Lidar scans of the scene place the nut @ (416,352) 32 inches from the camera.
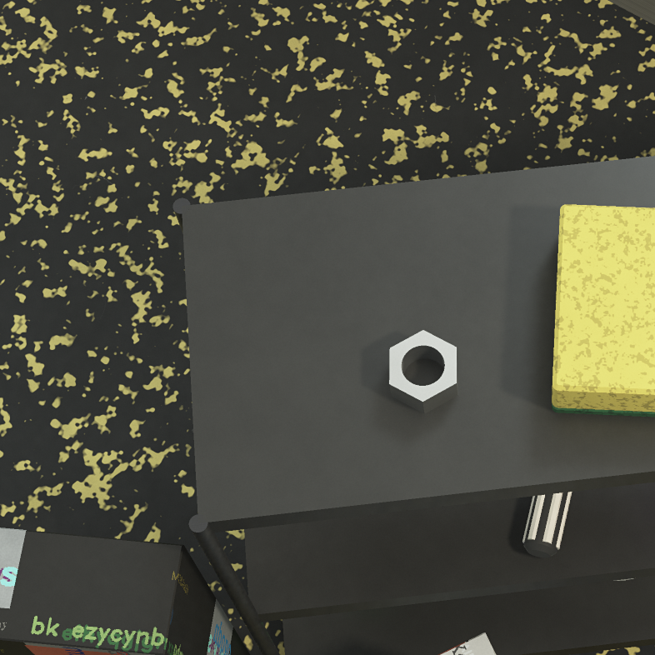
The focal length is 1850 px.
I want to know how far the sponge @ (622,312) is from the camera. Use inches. 31.4 inches
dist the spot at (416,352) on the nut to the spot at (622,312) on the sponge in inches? 3.6 inches
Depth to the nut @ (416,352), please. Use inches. 32 inches
